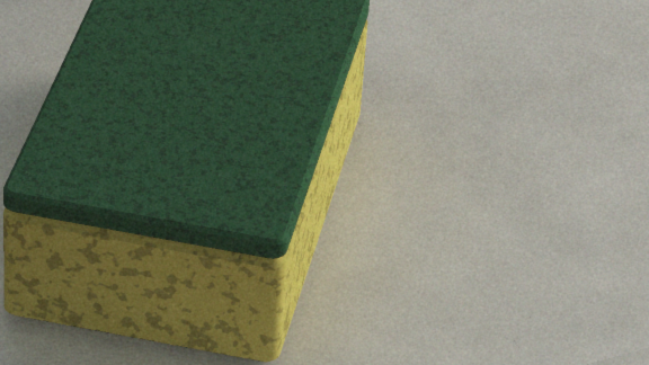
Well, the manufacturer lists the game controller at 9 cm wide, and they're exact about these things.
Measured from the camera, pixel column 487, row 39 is 81 cm away.
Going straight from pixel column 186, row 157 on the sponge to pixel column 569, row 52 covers 15 cm.
